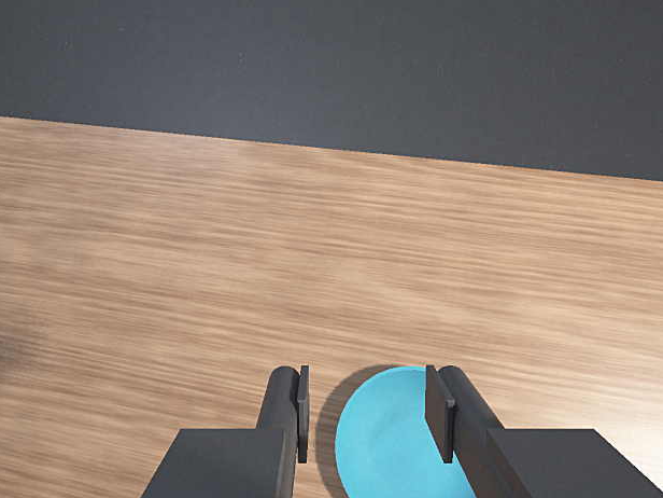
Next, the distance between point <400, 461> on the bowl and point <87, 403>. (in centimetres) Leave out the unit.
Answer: 27.3
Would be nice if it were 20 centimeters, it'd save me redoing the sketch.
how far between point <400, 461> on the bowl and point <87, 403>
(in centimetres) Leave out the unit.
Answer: 27.3
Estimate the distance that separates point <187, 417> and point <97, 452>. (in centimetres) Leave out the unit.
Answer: 8.1
